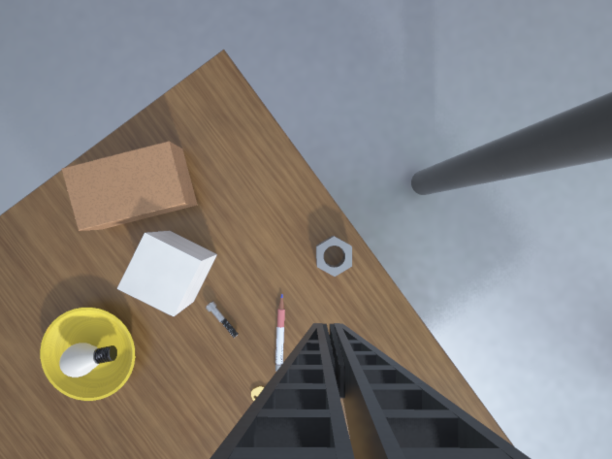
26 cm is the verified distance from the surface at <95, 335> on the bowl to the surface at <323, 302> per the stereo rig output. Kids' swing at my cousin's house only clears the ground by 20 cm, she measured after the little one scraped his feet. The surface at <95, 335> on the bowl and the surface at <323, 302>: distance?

26 cm

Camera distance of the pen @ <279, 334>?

38 cm

